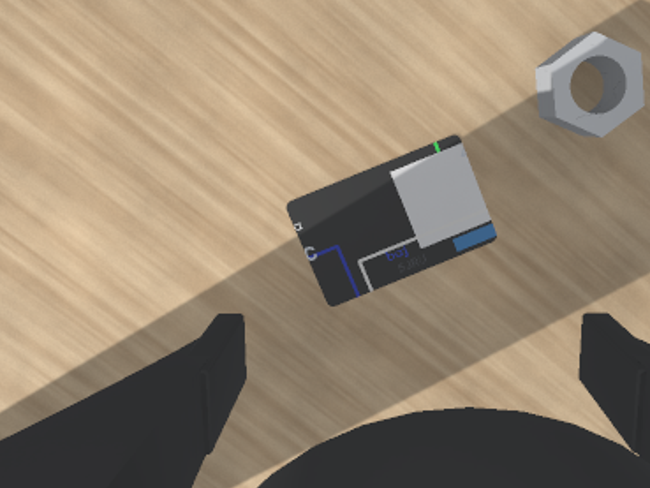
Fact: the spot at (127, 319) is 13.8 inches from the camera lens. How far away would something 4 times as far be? 55.2 inches
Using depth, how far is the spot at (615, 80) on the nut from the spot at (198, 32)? 9.6 inches
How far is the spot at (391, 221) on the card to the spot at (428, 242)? 1.1 inches
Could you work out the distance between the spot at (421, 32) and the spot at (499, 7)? 1.9 inches
